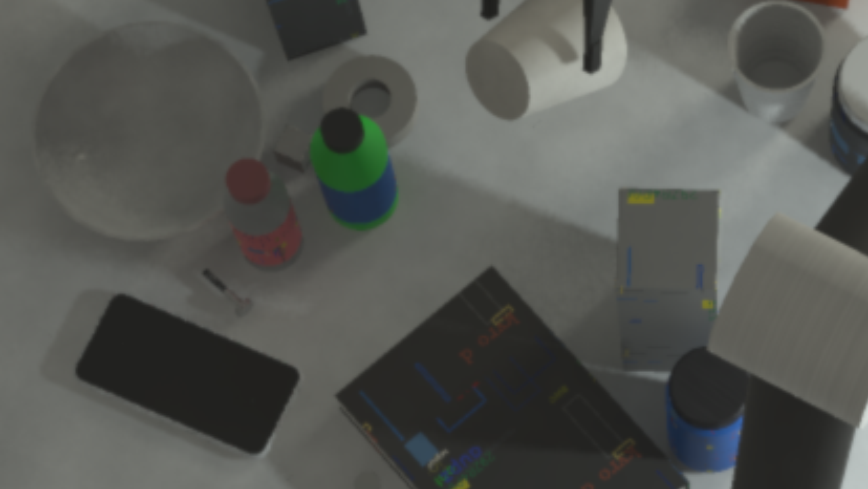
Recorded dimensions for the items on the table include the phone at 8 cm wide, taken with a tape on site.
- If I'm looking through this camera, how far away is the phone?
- about 262 cm
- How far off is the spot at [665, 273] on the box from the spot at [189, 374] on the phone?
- about 43 cm
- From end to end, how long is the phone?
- about 17 cm
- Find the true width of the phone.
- 8 cm
